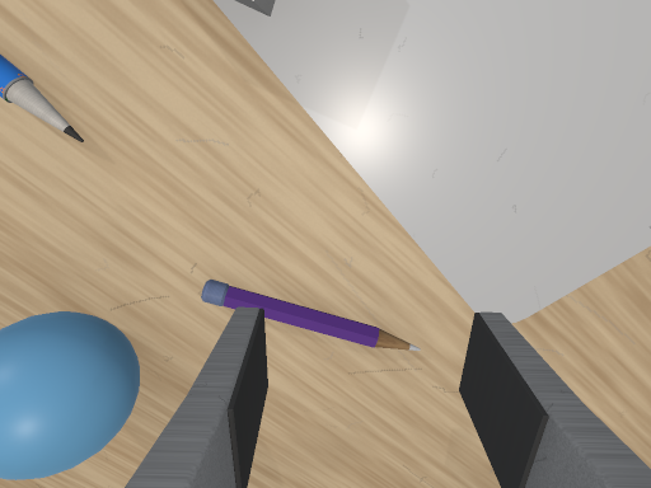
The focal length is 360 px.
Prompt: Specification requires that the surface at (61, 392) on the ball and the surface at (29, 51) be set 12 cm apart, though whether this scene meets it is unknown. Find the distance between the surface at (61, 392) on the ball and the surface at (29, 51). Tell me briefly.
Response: Around 10.9 cm, point to point.

